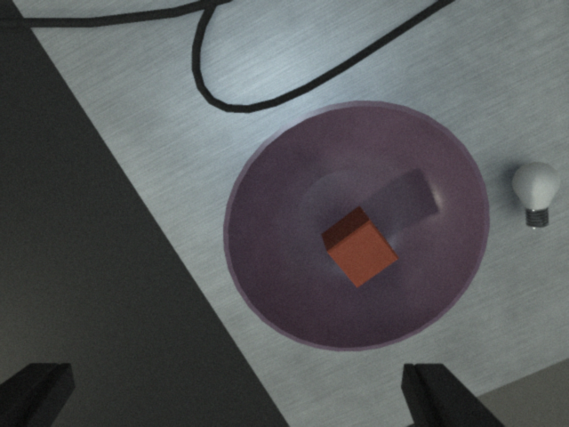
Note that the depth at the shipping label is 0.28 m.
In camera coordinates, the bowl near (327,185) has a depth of 0.284 m.
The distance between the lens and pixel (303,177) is 0.281 m.
